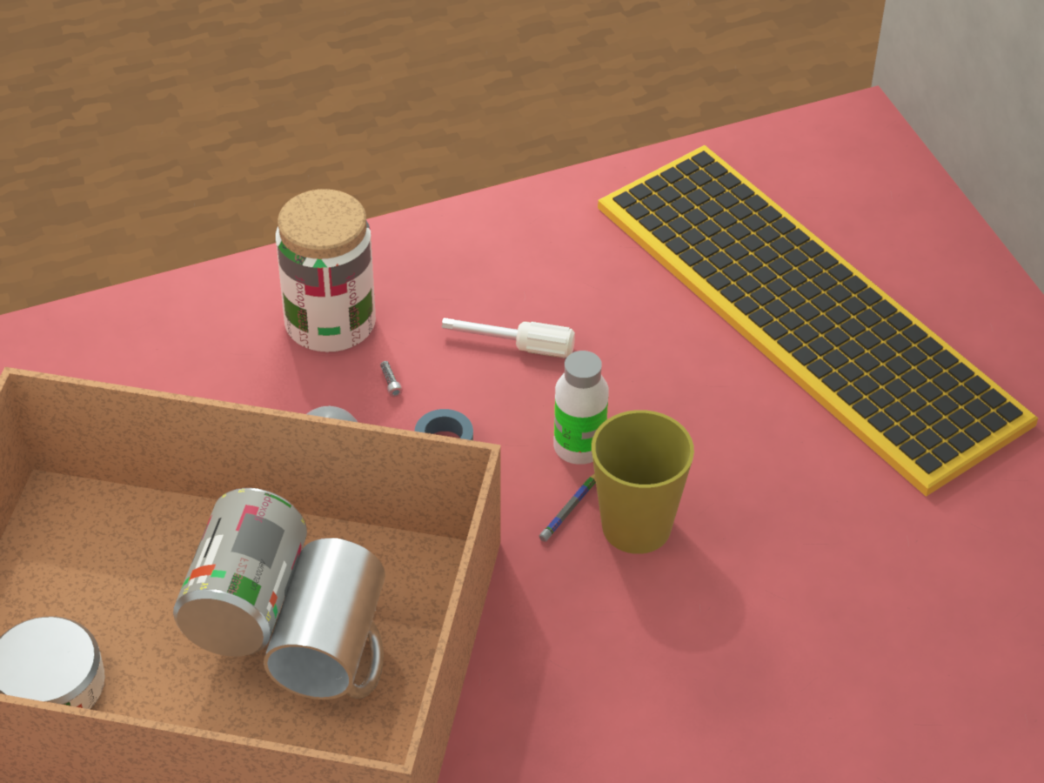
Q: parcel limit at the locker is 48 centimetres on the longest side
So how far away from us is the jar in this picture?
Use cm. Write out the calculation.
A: Physical span ≈ 14.1 cm
Edges: (319, 190), (333, 350)
Apparent span = √((333 - 319)² + (350 - 190)²) = 161 px
Focal length ≈ 2150 px
Distance = focal length × physical span / apparent span = 2150 × 14.1 / 161 = 188.3 cm
